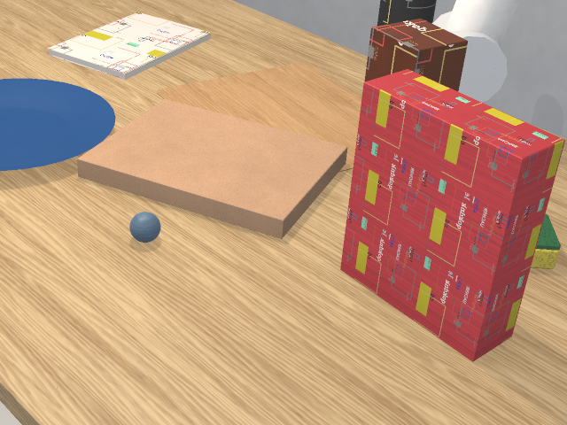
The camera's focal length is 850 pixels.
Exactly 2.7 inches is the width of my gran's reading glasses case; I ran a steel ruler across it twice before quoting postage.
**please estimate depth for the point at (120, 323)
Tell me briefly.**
The z-distance from the camera to the point at (120, 323) is 30 inches.

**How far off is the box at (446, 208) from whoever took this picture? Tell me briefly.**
The distance between the lens and the box at (446, 208) is 28.2 inches.

